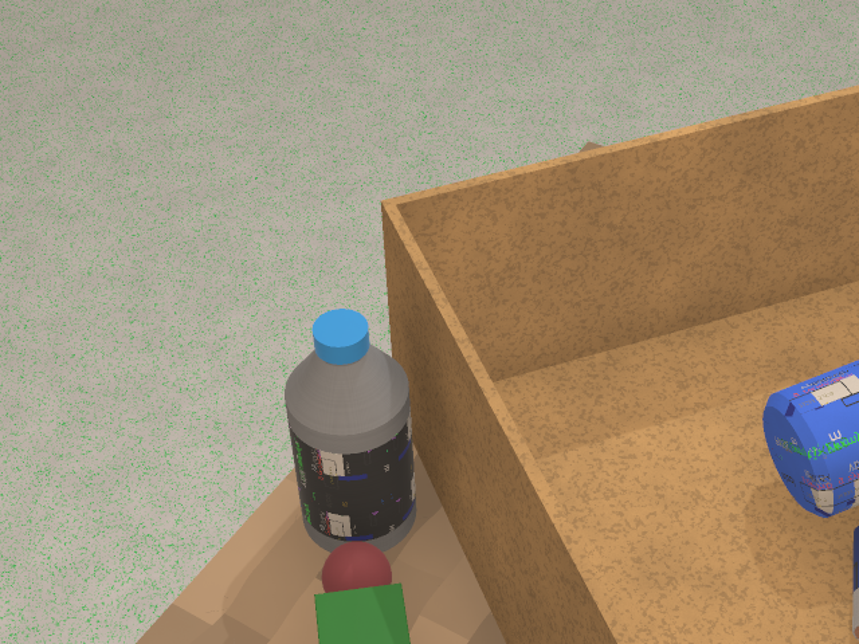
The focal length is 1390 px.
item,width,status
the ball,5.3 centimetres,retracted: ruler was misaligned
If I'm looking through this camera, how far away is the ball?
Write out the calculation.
Actual span ≈ 3.6 cm
Edges: (323, 569), (387, 560)
Span in pixels = √((387 - 323)² + (569 - 560)²) = 65 px
Distance from the camera = focal length · actual span / span in pixels = 1390 · 3.6 / 65 = 77.0 cm
